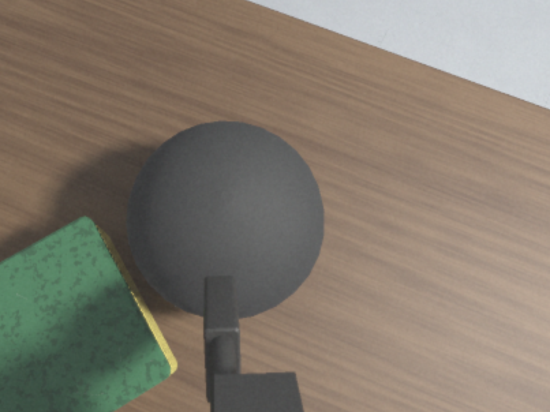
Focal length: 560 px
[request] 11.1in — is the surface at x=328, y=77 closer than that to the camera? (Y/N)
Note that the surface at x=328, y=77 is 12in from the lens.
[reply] N
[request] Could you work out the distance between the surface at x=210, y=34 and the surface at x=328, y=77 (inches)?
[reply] 2.7
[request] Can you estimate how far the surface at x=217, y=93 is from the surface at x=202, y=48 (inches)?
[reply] 1.1
